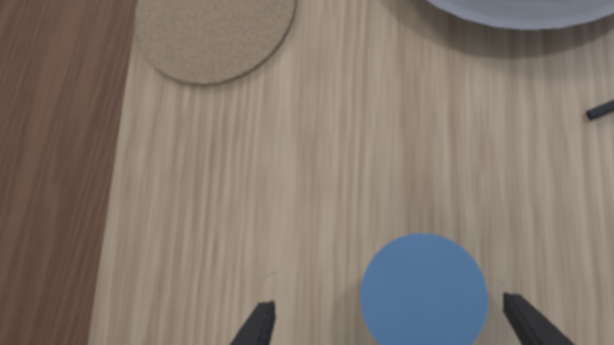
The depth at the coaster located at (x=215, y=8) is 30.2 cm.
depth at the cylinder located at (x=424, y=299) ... 20.4 cm
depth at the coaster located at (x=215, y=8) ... 30.2 cm
